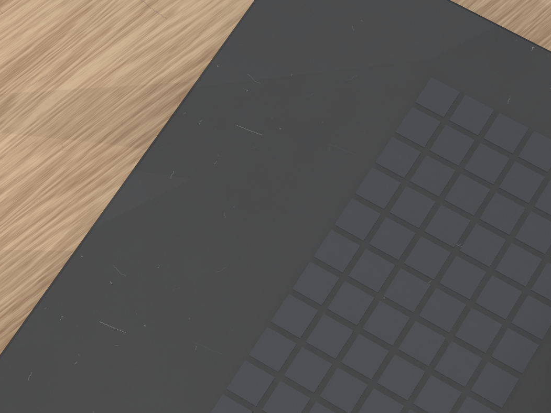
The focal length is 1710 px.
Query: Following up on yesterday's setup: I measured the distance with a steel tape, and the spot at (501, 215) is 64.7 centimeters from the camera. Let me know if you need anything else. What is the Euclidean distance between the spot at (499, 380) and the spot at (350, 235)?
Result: Straight line: 7.9 centimeters.
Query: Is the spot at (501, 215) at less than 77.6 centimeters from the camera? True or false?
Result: True
